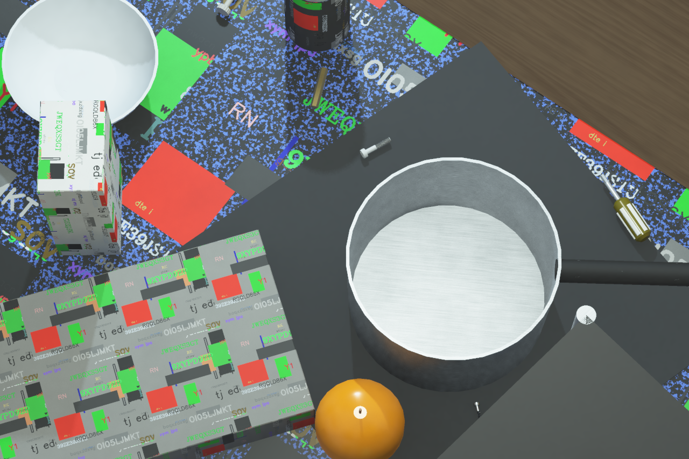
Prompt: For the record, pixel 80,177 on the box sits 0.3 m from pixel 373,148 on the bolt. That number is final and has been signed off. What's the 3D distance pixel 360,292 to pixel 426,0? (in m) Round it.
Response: 0.9

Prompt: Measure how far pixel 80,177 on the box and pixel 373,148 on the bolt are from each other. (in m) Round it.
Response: 0.3

